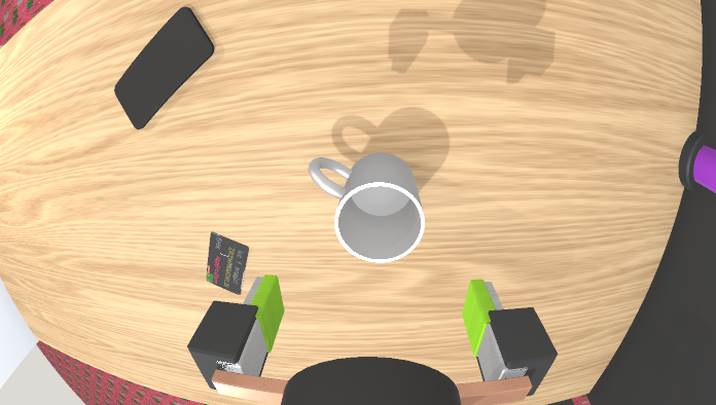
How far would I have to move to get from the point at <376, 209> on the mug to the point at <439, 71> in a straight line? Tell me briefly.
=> Looks like 6 inches.
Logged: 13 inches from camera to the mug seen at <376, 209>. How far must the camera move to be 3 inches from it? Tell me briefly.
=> It works out to 10 inches.
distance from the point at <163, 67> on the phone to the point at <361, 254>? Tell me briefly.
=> Straight line: 11.4 inches.
